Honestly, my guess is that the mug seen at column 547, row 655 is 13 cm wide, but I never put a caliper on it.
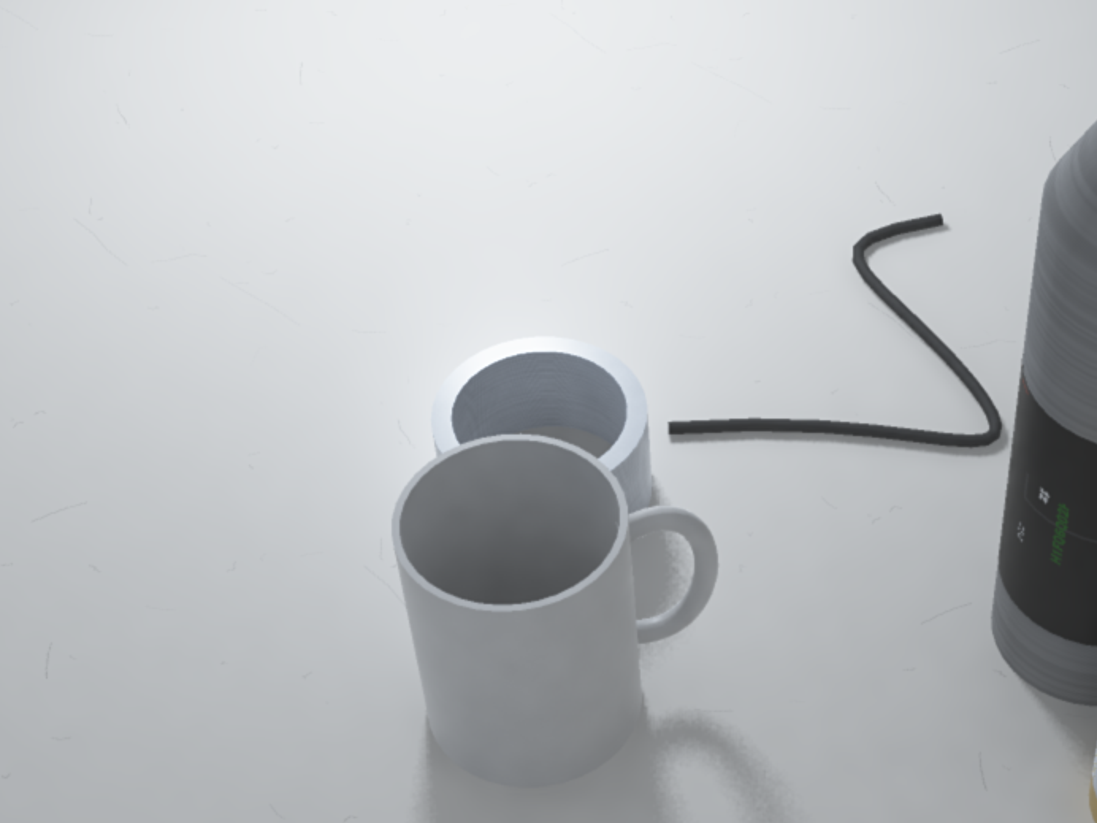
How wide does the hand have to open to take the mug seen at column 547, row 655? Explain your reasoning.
Distance from the camera: about 89.2 cm
Edge pixels: (392, 534), (639, 676)
Apparent span = sqrt((639 - 392)^2 + (676 - 534)^2) = 285 px
Focal length: about 2280 px
Actual span = distance from the camera * apparent span / focal length = 89.2 * 285 / 2280 = 11.2 cm
